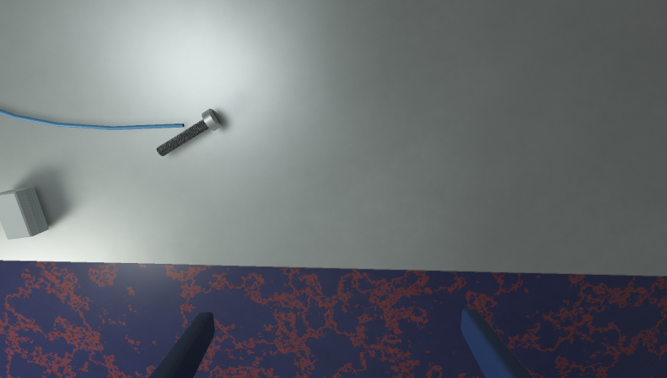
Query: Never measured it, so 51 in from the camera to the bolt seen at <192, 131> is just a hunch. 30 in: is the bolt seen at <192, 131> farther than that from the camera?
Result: no
